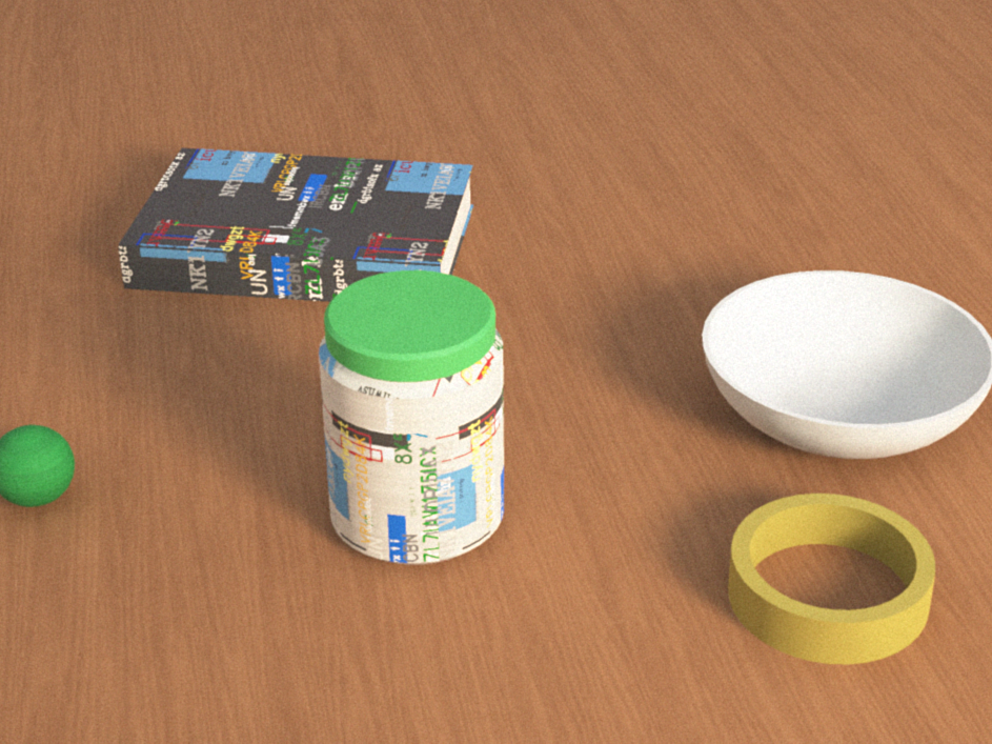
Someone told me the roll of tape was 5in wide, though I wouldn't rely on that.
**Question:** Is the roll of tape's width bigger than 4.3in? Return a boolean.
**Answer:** false

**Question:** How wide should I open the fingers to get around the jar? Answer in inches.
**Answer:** 3.2

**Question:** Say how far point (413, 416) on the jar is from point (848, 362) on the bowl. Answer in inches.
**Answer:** 11.7

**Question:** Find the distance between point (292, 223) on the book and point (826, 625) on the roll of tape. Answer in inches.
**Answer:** 17.4

